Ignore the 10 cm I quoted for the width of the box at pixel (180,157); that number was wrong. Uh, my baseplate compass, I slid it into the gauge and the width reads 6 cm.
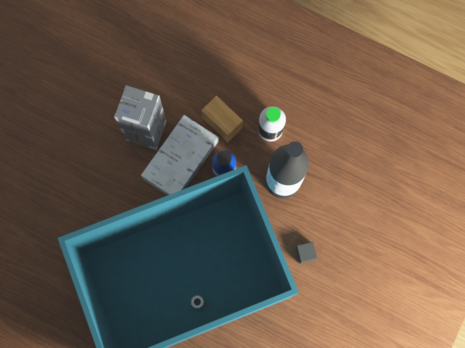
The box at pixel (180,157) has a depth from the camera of 164 cm.
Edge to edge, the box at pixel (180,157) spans 9 cm.
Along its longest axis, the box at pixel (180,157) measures 17 cm.
